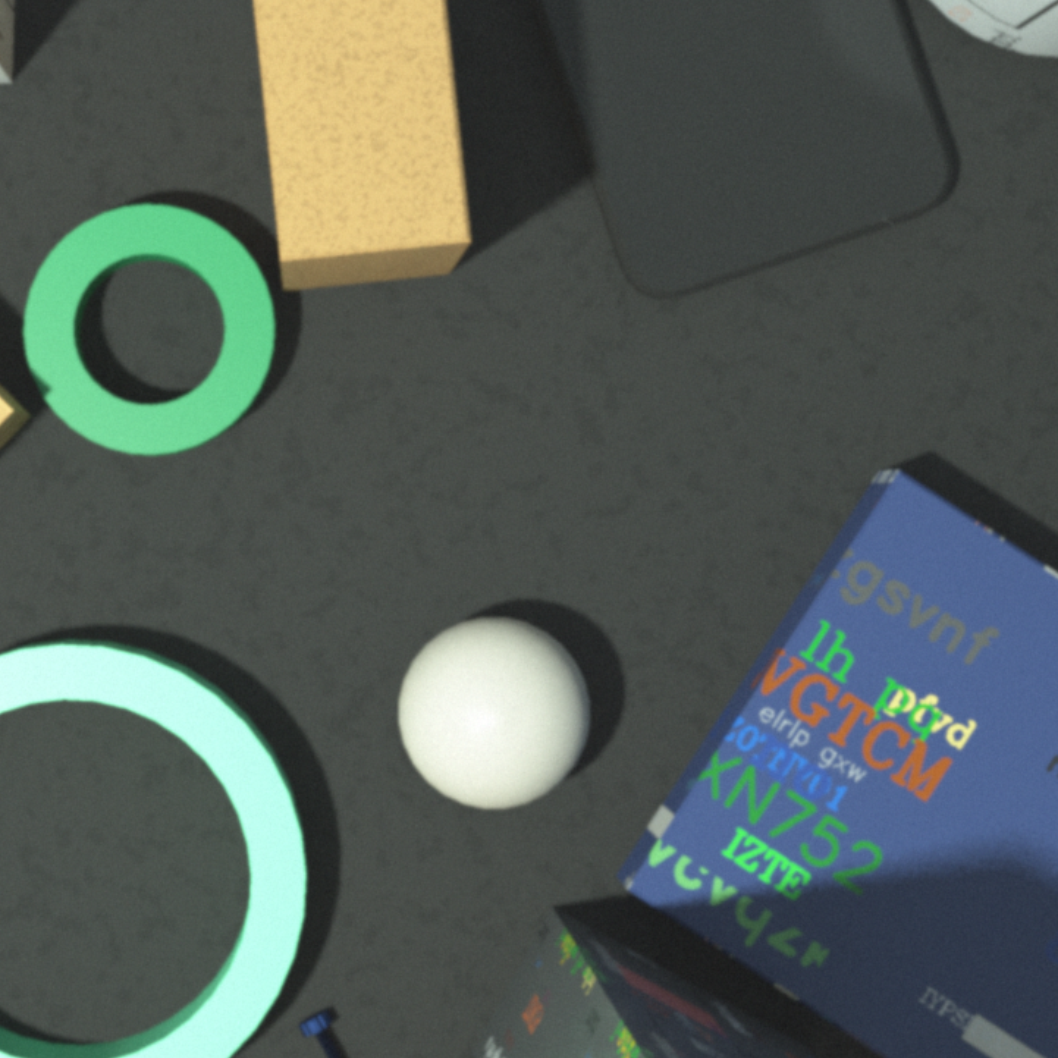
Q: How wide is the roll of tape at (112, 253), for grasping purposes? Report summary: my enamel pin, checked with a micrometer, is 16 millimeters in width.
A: I'd put it at 52 millimeters.
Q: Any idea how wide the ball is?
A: roughly 39 millimeters
